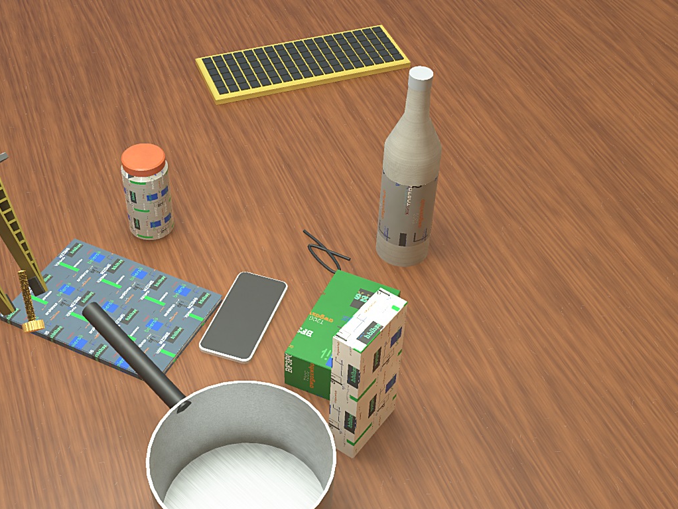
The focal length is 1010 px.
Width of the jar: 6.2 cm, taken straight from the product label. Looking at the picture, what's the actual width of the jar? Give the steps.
Actual span ≈ 6.2 cm, as given
Answer: 6.2 cm
